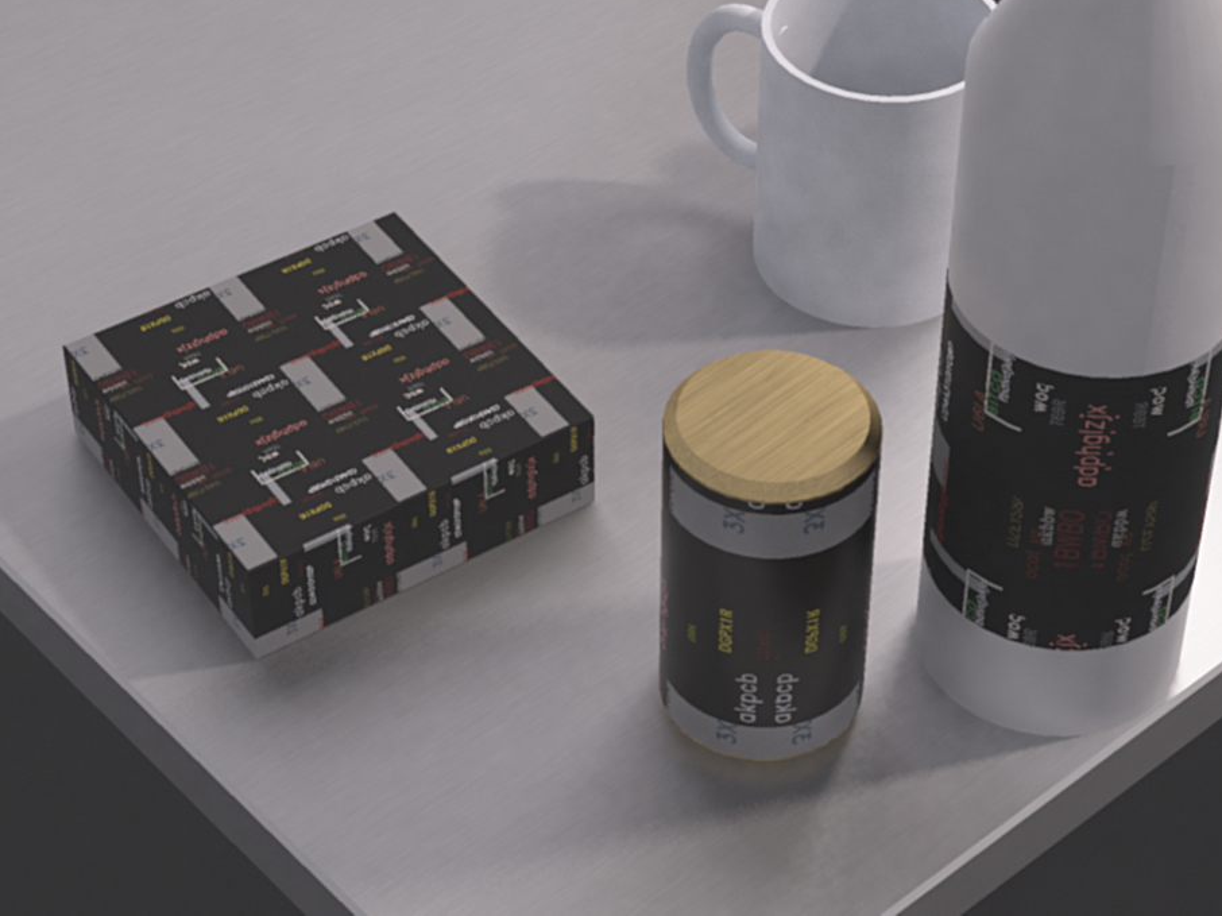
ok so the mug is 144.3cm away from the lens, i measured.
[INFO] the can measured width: 8.4cm
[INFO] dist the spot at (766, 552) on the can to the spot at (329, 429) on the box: 24.4cm
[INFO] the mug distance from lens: 144.3cm
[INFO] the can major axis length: 17.2cm
